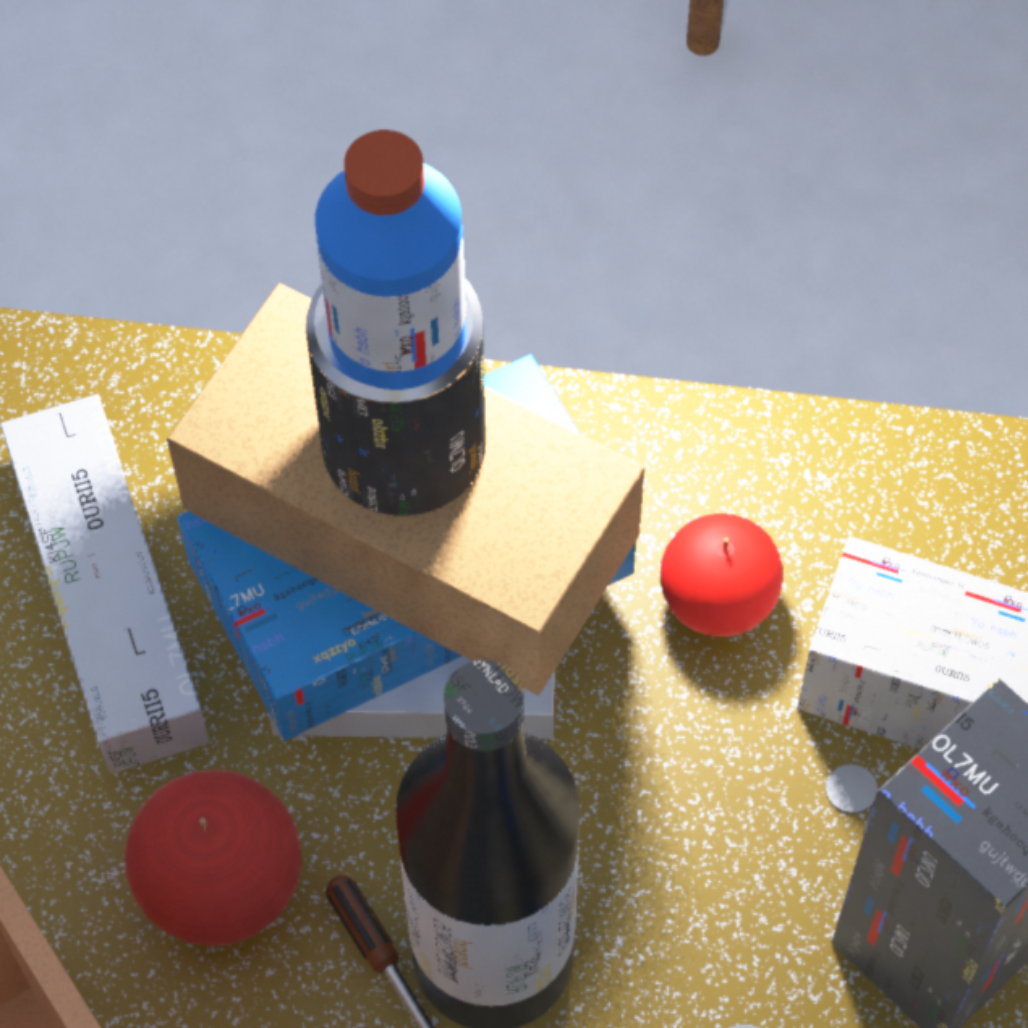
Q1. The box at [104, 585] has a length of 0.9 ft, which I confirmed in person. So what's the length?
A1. It's 0.9 ft long.

